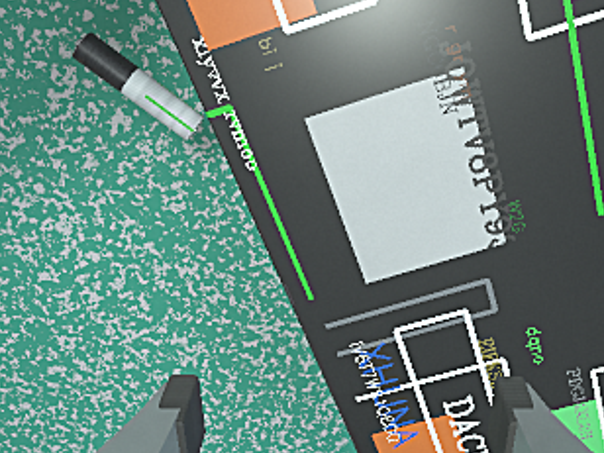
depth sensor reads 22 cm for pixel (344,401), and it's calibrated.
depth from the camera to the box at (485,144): 18 cm.
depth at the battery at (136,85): 22 cm.
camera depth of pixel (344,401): 22 cm.
